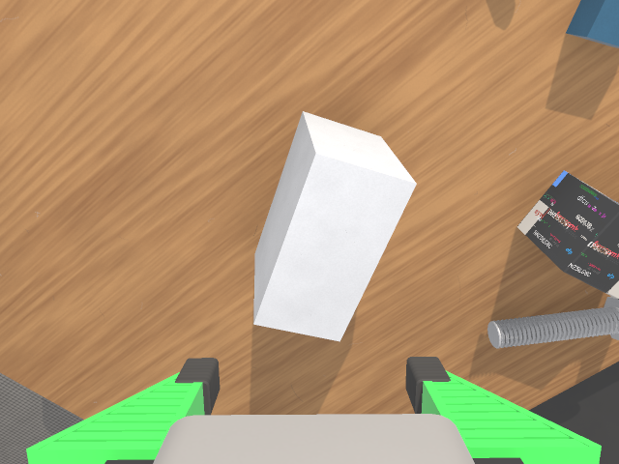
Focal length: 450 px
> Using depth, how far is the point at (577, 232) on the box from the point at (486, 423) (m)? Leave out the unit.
0.19
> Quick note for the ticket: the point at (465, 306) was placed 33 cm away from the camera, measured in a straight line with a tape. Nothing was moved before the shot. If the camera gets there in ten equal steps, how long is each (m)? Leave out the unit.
0.033
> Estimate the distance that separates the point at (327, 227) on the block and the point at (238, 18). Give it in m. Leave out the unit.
0.113
